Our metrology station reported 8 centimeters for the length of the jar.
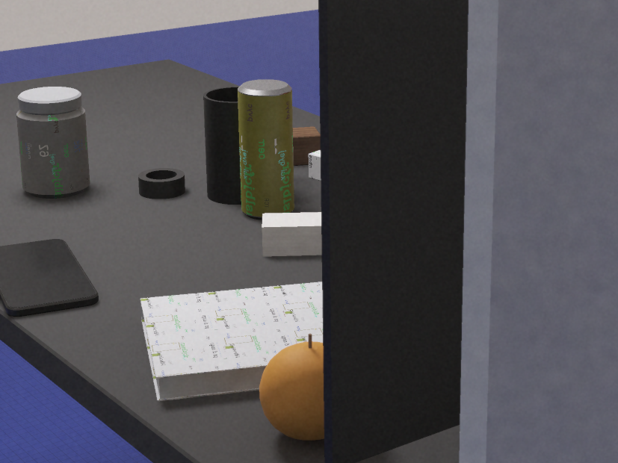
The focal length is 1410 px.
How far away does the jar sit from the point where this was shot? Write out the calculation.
Physical span = 8.0 cm (from the question)
Opposite edges: (48, 86), (57, 198)
Apparent span = sqrt((57 - 48)**2 + (198 - 86)**2) = 112 px
Distance = focal length * physical span / apparent span = 1410 * 8.0 / 112 = 100.7 cm
